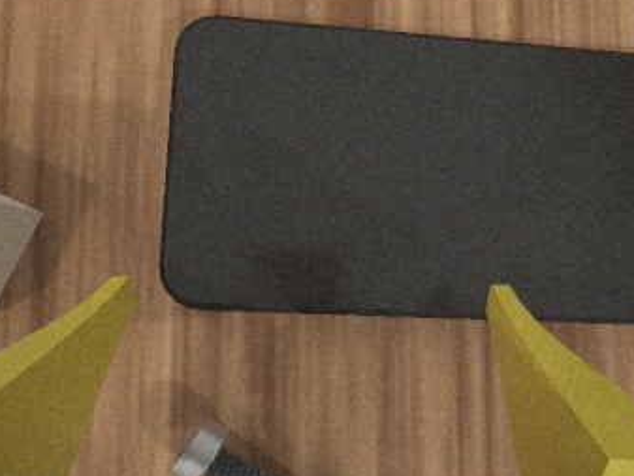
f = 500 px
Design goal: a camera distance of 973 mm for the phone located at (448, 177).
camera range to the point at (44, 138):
135 mm
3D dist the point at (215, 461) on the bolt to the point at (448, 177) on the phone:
91 mm
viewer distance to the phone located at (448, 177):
129 mm
